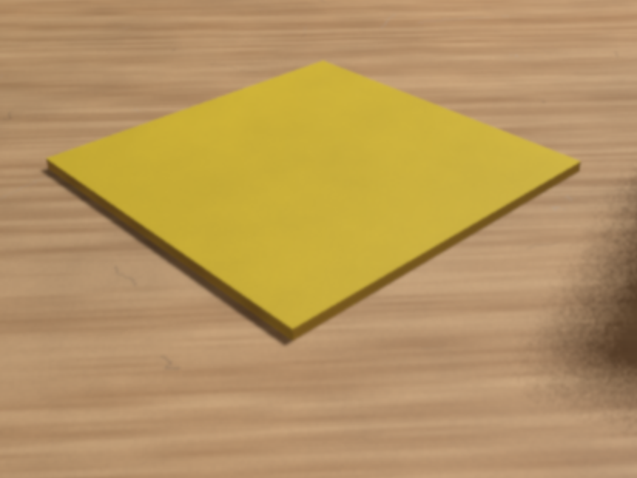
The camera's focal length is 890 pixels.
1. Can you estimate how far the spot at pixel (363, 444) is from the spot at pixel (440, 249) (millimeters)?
62
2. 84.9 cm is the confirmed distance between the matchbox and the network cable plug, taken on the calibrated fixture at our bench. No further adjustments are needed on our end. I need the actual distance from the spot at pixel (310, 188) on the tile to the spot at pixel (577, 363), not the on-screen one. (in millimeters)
83
